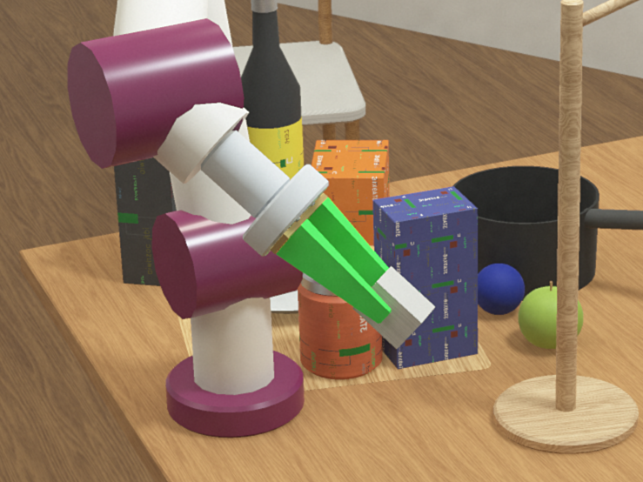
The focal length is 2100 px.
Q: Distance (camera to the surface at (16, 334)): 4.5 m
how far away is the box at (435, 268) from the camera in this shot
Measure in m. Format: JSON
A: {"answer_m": 2.33}
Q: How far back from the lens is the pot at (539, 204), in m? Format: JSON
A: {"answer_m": 2.65}
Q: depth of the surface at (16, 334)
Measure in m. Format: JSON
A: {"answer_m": 4.5}
